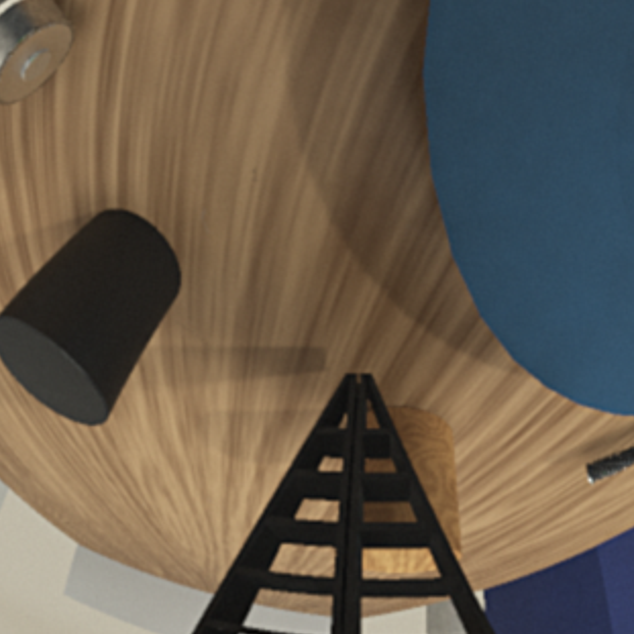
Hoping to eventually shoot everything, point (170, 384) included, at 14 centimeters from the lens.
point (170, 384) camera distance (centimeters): 16
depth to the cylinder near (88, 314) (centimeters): 8.1
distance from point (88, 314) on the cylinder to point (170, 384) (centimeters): 8.5
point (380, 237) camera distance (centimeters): 9.7
